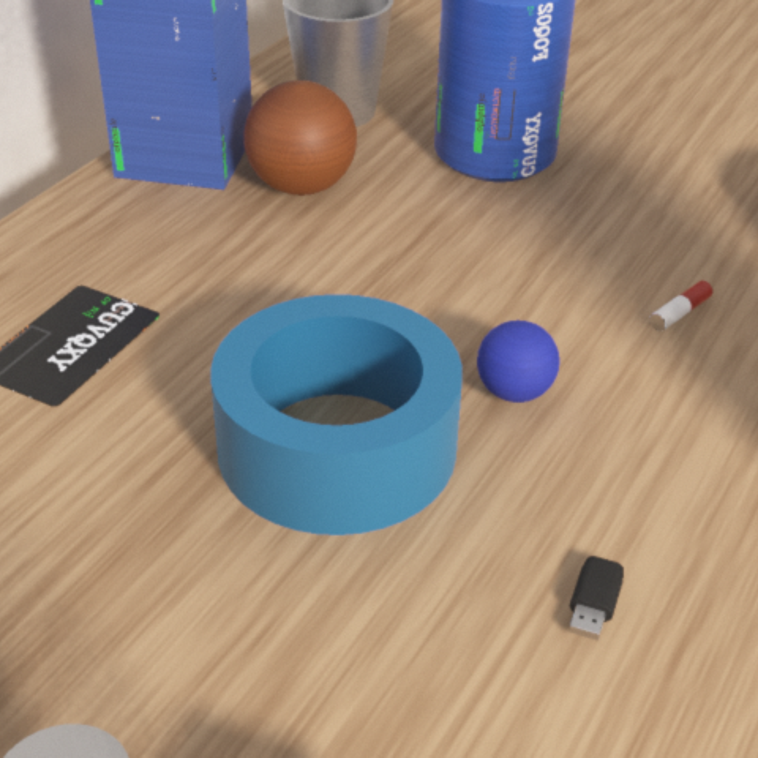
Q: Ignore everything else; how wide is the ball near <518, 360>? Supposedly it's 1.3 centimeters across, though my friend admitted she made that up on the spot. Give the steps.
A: Distance from the camera ≈ 58.7 cm
Opposite edges: (477, 361), (558, 361)
Span in pixels = 558 - 477 = 81 px
Focal length ≈ 1240 px
Real span = distance from the camera * span in pixels / focal length = 58.7 * 81 / 1240 = 3.8 cm
